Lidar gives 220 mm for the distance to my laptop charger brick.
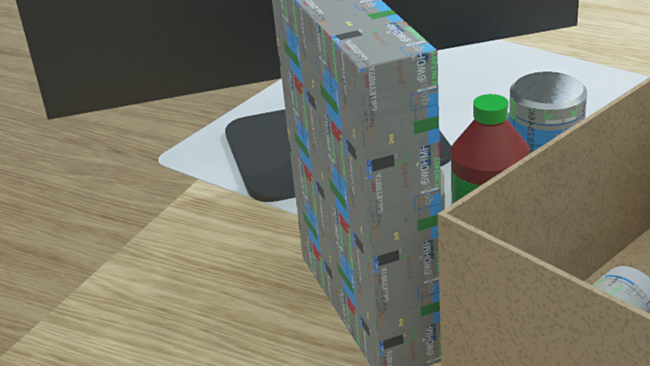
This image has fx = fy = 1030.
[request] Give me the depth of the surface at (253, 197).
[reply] 1043 mm
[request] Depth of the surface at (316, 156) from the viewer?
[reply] 817 mm
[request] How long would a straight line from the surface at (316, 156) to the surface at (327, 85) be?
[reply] 91 mm
